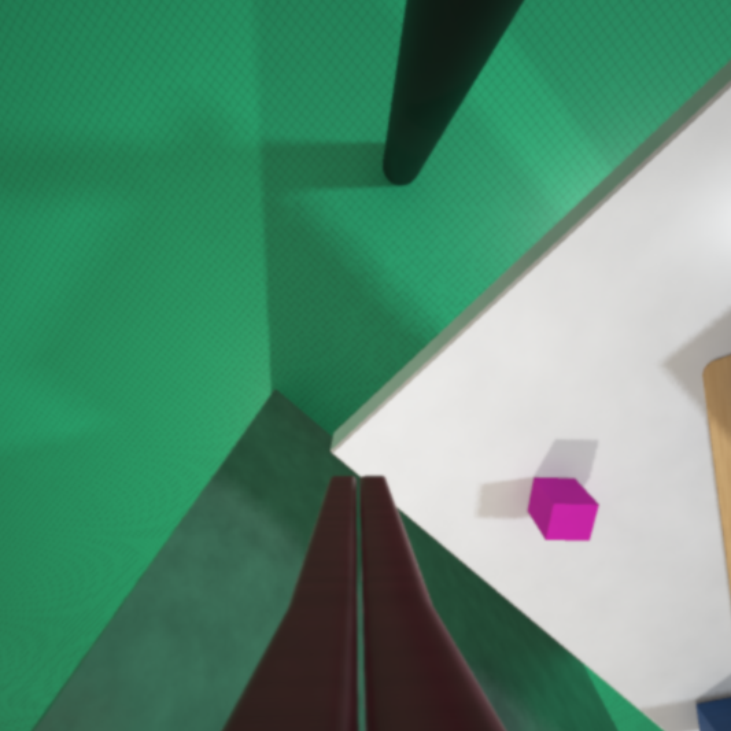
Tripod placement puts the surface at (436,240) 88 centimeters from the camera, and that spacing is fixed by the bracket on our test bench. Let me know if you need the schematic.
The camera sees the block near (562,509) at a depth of 22 centimeters.
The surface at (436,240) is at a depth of 88 centimeters.
